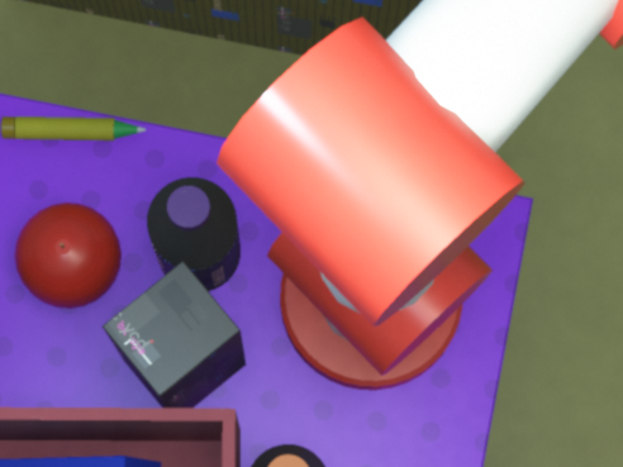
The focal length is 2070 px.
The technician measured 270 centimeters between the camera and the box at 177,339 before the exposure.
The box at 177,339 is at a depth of 270 centimeters.
